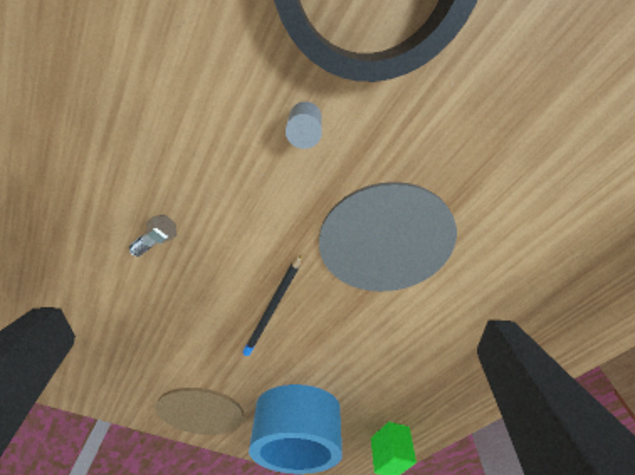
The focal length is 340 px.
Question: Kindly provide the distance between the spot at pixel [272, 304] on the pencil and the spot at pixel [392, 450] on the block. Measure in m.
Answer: 0.248 metres

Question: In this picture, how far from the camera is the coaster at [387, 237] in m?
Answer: 0.257 metres

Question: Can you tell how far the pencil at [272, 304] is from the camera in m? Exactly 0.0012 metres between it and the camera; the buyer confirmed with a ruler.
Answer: It looks closer to 0.299 metres, so I'd double-check that 0.0012 metres.

